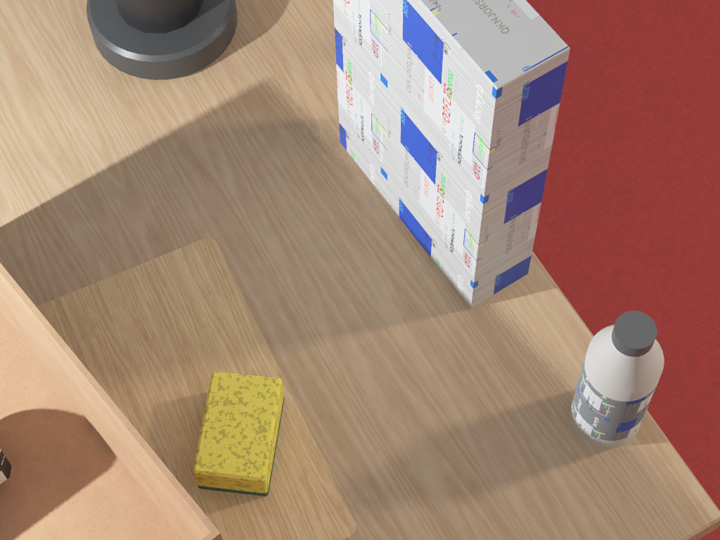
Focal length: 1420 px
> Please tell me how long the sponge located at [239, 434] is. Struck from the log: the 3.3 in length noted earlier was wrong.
3.6 in
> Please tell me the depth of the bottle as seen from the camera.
40 in
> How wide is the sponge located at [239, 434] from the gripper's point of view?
2.3 in
